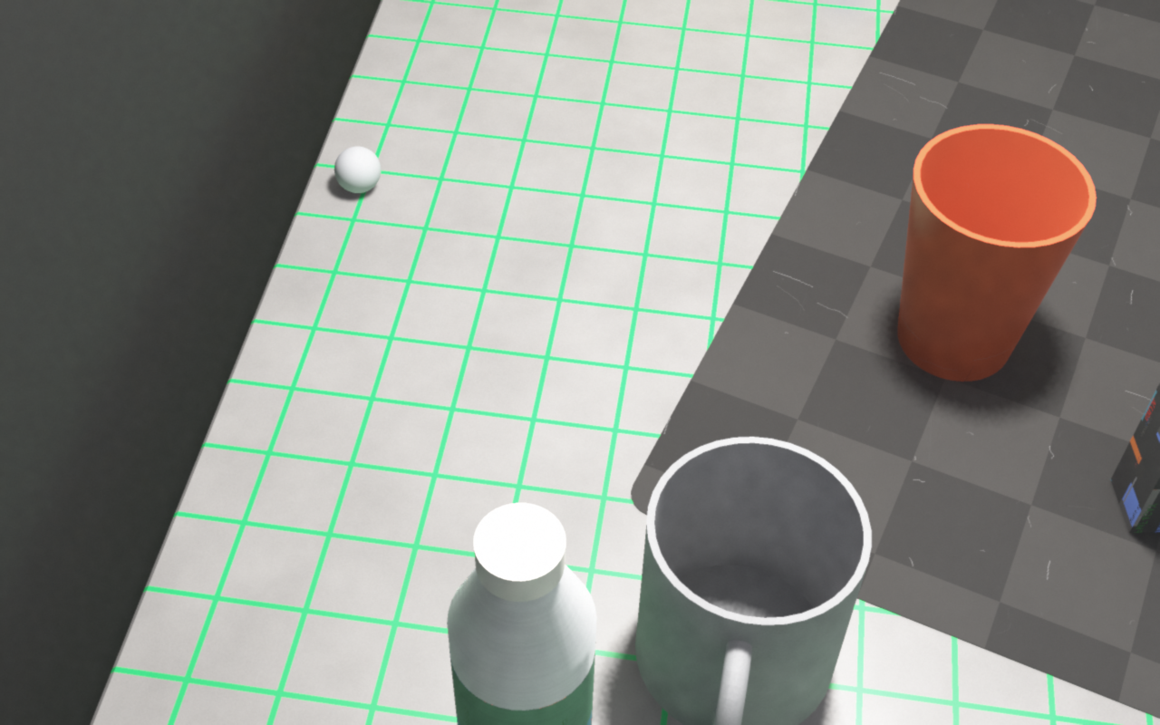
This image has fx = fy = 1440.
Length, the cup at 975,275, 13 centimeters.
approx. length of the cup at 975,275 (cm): 13
